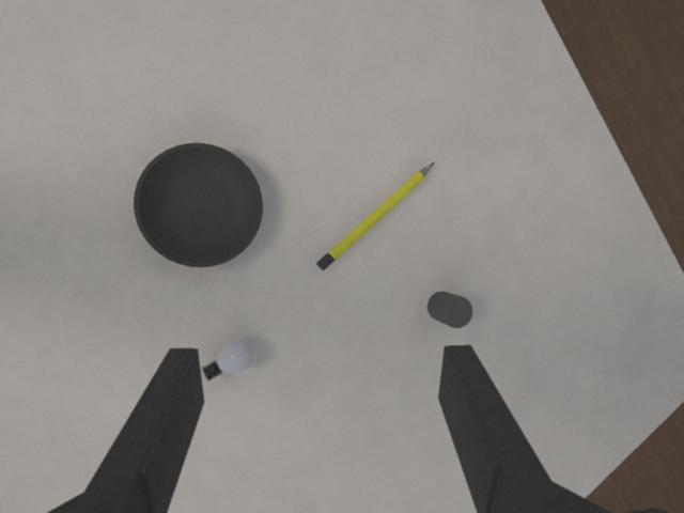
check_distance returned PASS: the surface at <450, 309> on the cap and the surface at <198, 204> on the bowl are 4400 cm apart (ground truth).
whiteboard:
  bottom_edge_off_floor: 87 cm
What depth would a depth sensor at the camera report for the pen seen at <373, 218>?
36.2 cm.

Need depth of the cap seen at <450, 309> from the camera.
36 cm.

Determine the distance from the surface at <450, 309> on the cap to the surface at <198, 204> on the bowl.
I think there's been a mix-up: it looks like 20.2 cm, not 4400 cm.

